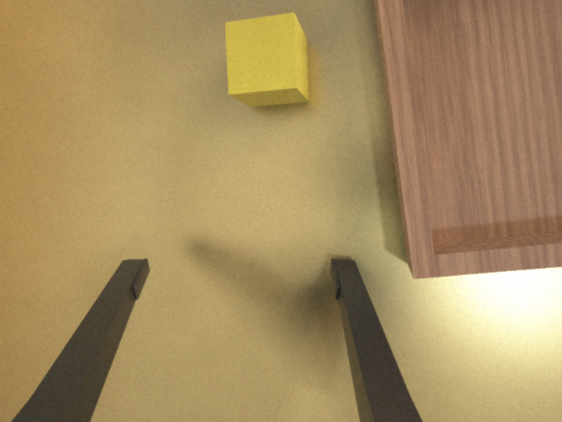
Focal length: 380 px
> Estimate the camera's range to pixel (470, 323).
About 133 millimeters.
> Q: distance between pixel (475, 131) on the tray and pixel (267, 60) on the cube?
About 71 millimeters.
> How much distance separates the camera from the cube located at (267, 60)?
About 119 millimeters.
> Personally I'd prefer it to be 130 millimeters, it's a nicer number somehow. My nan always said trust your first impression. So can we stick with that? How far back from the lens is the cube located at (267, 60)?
About 119 millimeters.
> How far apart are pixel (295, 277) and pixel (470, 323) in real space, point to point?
About 63 millimeters.
